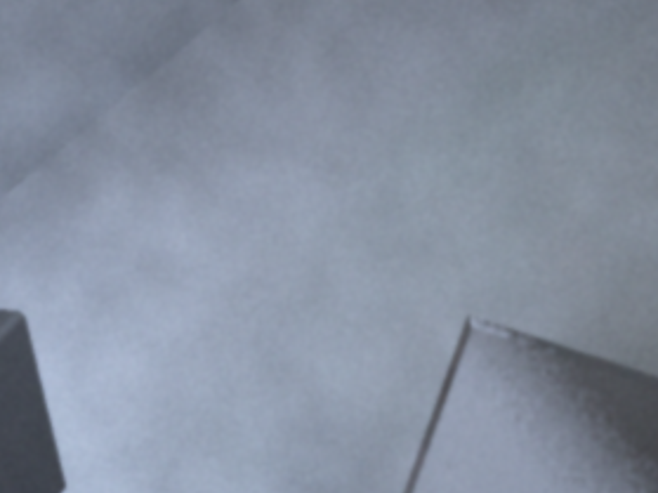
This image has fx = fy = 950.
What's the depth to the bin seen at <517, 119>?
It's roughly 13.4cm from the lens.

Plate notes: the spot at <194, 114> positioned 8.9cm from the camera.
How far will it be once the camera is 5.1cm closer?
That would be 3.8cm.

